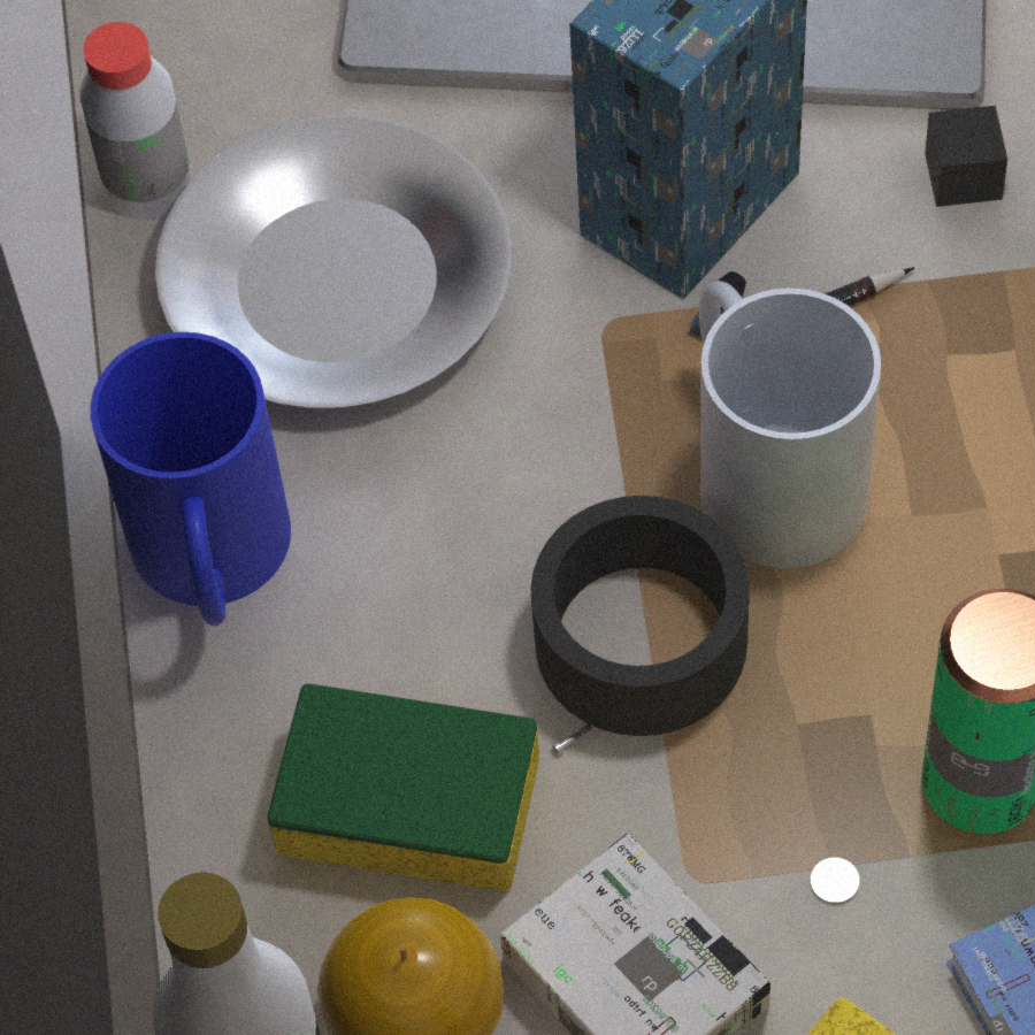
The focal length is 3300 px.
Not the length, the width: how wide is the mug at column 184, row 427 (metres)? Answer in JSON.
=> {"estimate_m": 0.07}
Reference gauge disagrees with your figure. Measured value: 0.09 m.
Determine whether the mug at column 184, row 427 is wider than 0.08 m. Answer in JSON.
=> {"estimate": true}
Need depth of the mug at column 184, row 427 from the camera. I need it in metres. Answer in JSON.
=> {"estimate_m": 1.86}
